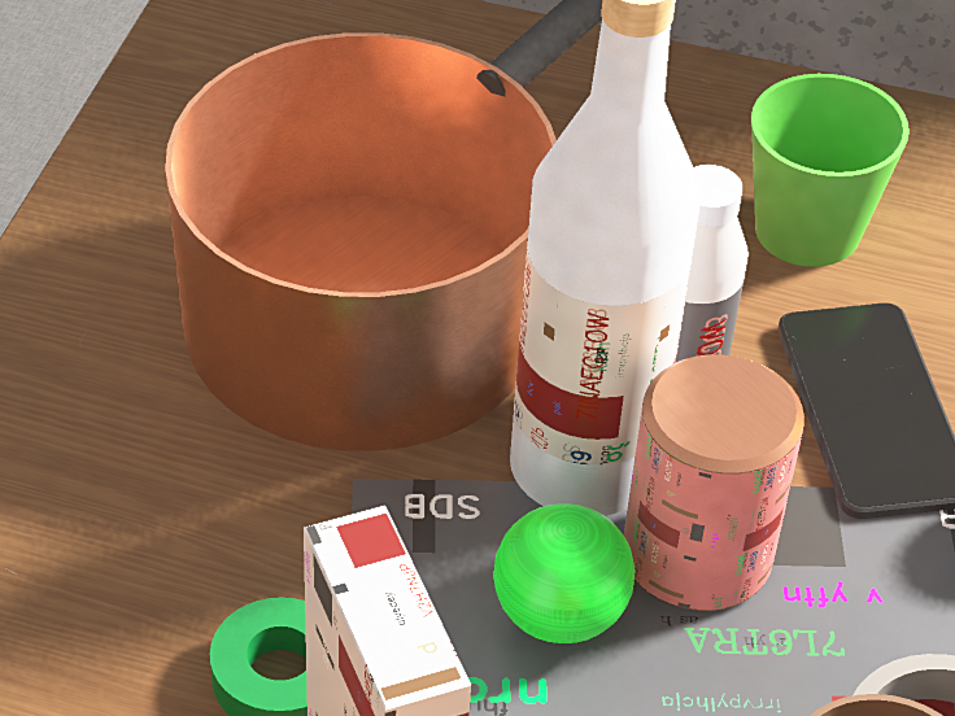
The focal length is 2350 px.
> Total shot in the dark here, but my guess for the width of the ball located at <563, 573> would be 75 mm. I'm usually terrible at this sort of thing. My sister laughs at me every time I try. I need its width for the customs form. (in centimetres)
6.5 cm.
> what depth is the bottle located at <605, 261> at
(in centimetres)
104.9 cm.
